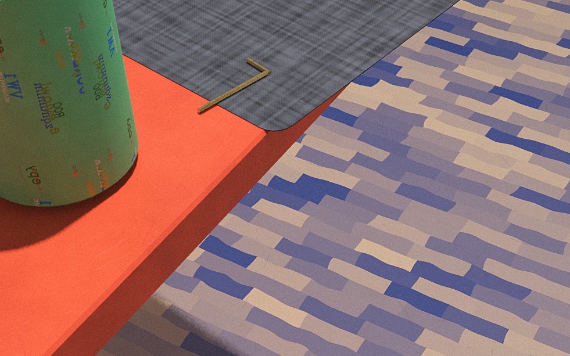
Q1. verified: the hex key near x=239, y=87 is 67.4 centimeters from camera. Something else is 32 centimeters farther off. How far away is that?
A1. 99.4 centimeters

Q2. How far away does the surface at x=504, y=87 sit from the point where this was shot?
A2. about 214 centimeters

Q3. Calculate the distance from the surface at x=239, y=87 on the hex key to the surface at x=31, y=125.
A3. about 16.3 centimeters

